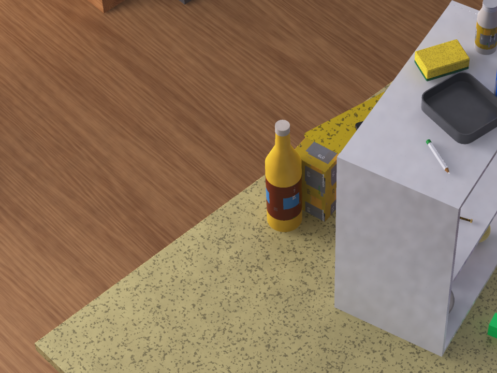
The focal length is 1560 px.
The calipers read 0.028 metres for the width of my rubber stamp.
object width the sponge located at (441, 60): 0.06 metres.
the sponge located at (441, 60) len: 0.1 metres.
